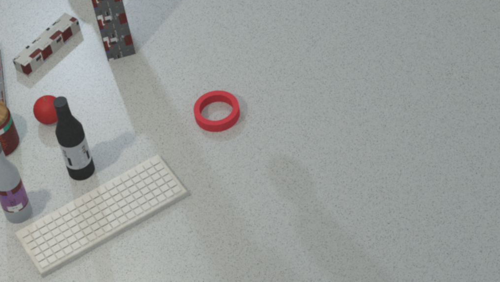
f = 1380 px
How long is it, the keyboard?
Approximately 0.36 m.
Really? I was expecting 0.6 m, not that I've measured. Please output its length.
Approximately 0.36 m.
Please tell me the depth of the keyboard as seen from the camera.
Approximately 2.95 m.
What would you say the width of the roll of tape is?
Approximately 0.1 m.
